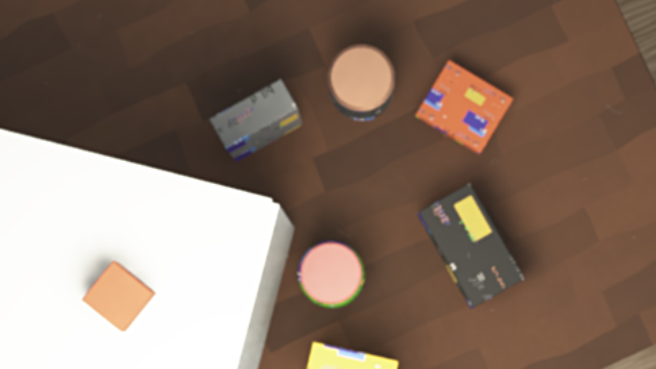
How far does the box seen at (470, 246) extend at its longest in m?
0.12

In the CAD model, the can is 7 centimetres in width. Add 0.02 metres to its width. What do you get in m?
0.09

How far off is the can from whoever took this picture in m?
2.28

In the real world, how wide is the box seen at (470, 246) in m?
0.06

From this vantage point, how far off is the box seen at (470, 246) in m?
2.3

